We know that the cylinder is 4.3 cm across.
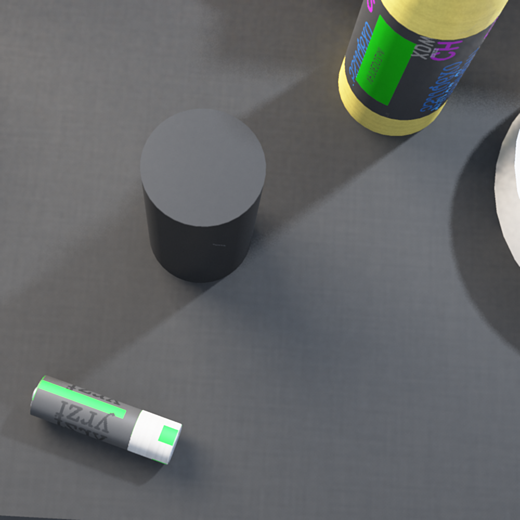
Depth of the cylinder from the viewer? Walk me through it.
True size = 4.3 cm (your figure)
Edge pixels: (144, 203), (262, 187)
Size in the image = √((262 - 144)² + (203 - 187)²) = 119 px
Focal length ≈ 970 px
Depth = focal length × true size / size in the image = 970 × 4.3 / 119 = 35.1 cm
